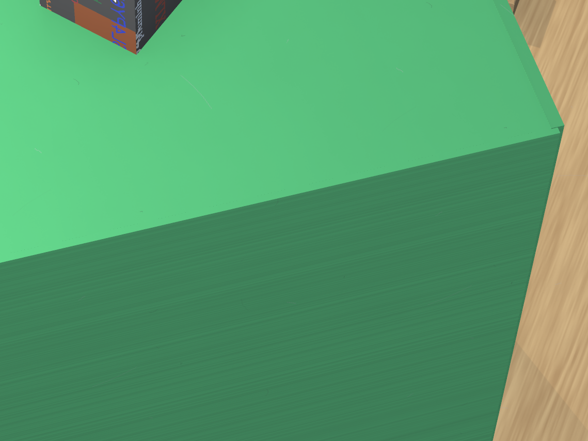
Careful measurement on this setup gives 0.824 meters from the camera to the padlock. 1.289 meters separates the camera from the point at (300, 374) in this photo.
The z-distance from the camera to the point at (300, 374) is 1.289 meters.
